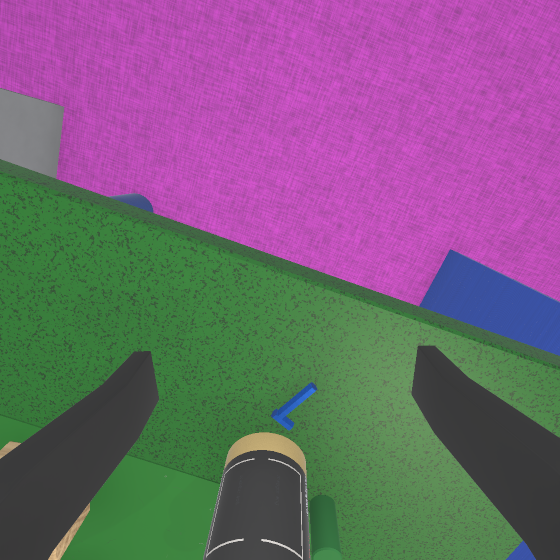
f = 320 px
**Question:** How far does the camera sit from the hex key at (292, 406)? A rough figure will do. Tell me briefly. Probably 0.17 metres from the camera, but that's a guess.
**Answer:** In camera coordinates, the hex key at (292, 406) has a depth of 0.21 metres.

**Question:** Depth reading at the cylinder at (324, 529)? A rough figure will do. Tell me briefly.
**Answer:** The distance between the lens and the cylinder at (324, 529) is 0.22 metres.

